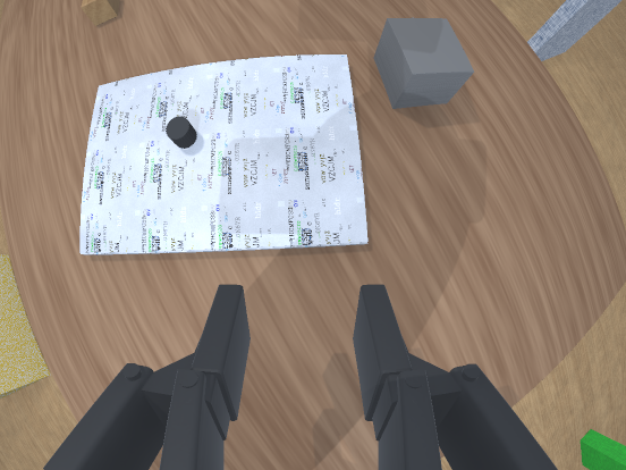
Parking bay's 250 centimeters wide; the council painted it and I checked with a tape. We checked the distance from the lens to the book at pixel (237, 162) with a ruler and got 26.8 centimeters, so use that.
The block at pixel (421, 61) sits 23.2 centimeters from the camera.
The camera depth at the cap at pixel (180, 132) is 24.5 centimeters.
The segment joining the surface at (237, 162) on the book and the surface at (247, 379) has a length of 19.9 centimeters.
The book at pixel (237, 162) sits 26.8 centimeters from the camera.
